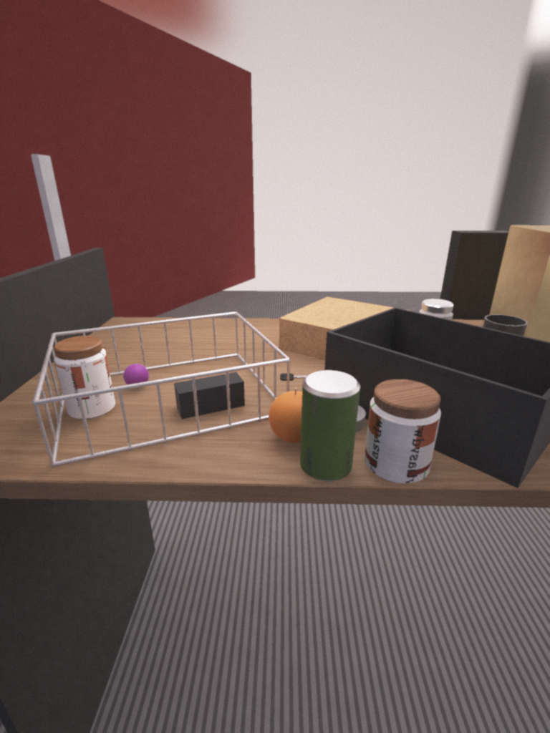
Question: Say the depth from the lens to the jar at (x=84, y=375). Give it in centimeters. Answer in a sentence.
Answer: The depth of the jar at (x=84, y=375) is 57.3 cm.

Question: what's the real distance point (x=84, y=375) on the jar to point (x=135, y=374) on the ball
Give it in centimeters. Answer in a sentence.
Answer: As the crow flies, point (x=84, y=375) on the jar to point (x=135, y=374) on the ball is 11.2 cm.

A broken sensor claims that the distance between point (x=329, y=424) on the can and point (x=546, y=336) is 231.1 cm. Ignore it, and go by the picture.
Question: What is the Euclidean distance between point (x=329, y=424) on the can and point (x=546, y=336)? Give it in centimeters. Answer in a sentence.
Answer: The straight-line distance between point (x=329, y=424) on the can and point (x=546, y=336) is 246.8 cm.

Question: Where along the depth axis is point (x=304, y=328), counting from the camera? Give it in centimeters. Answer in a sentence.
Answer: Measured from the camera, point (x=304, y=328) is 81.8 cm away.

